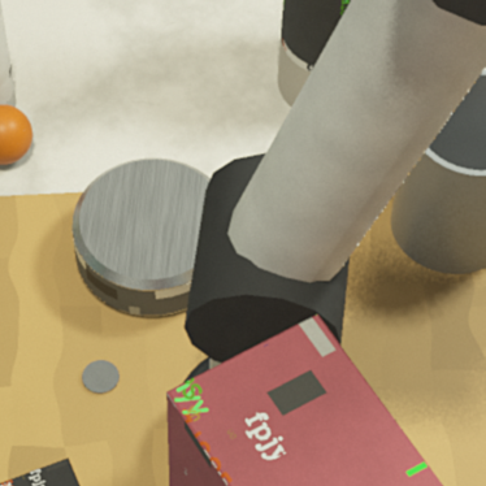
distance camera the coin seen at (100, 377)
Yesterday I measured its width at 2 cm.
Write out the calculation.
Real size ≈ 2.0 cm (given)
Opposite edges: (82, 376), (118, 376)
Size in the image = 118 - 82 = 36 px
Focal length ≈ 1550 px
Distance from the camera = focal length × real size / size in the image = 1550 × 2.0 / 36 = 86.1 cm
